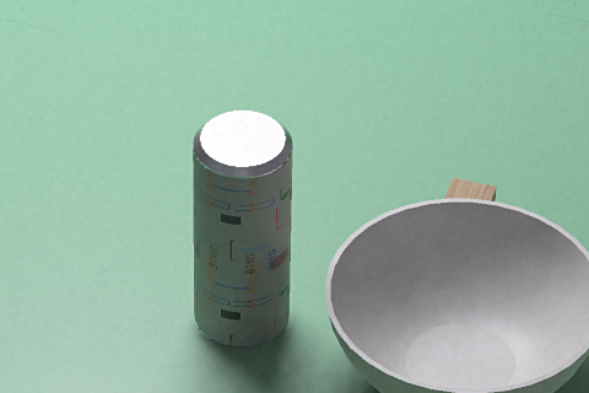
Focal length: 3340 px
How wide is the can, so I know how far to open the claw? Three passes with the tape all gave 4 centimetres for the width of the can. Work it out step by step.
True span ≈ 4.0 cm (as stated)
There's nothing to calculate: the width is 4.0 cm.
